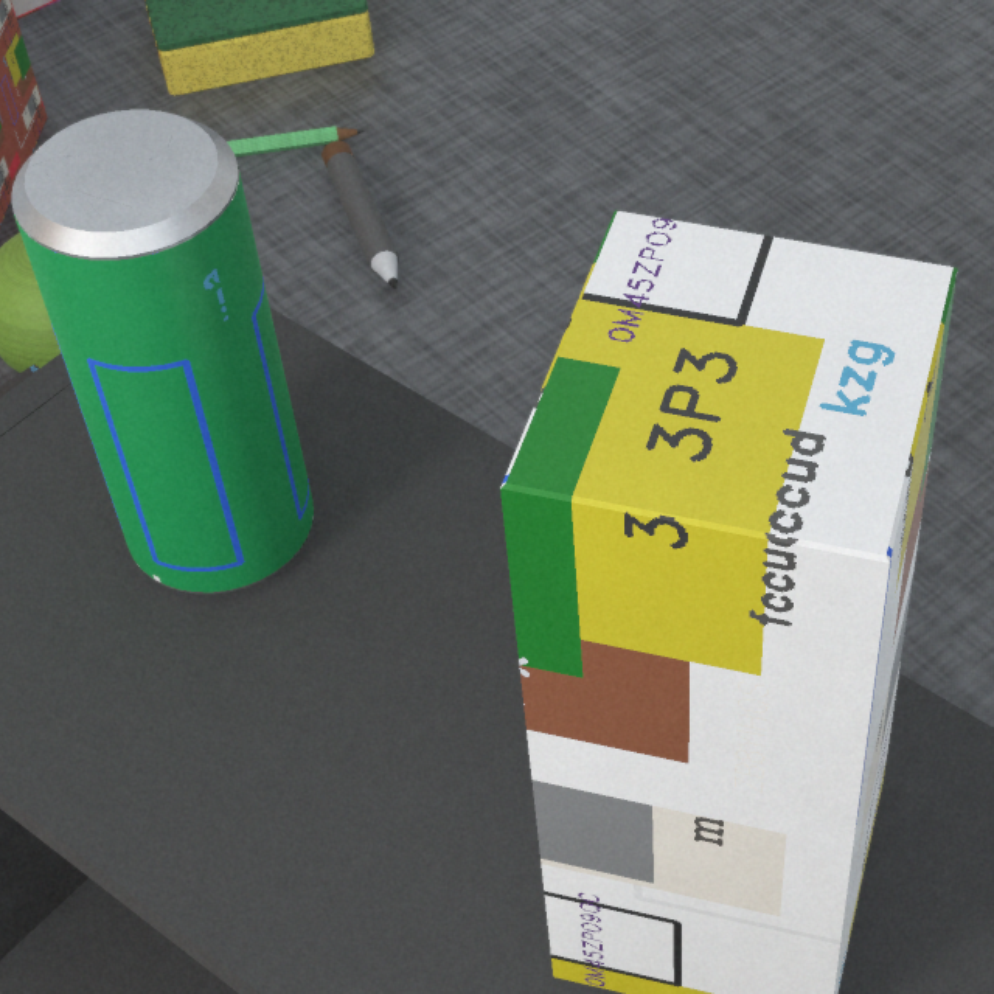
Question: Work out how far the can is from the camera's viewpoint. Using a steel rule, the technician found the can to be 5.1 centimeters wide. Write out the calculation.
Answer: True span = 5.1 cm (as stated)
Edges: (72, 384), (271, 318)
Span in the image = √((271 - 72)² + (384 - 318)²) = 210 px
Focal length ≈ 1940 px
Depth = focal length × true span / span in the image = 1940 × 5.1 / 210 = 47.1 cm
